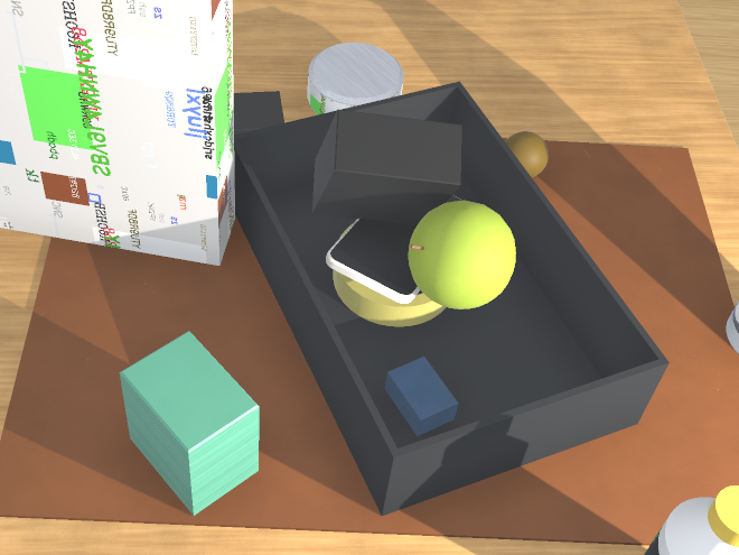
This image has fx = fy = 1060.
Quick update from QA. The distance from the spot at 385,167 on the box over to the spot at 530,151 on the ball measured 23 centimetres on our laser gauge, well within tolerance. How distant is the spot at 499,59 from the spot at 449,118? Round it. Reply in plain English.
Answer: It comes to 17 centimetres.
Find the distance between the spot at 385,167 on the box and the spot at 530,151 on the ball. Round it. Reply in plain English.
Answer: Based on your figure, 23 centimetres.
